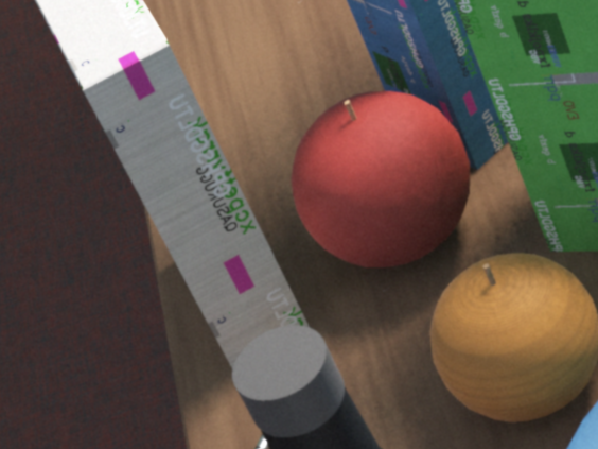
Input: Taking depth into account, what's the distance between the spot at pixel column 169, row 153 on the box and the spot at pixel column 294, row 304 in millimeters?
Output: Approximately 108mm.
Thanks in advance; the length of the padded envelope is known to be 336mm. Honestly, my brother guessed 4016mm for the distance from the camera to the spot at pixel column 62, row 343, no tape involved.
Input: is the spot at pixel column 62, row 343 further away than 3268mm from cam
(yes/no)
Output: No.
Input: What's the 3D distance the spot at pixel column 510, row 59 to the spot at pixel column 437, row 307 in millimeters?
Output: Approximately 106mm.
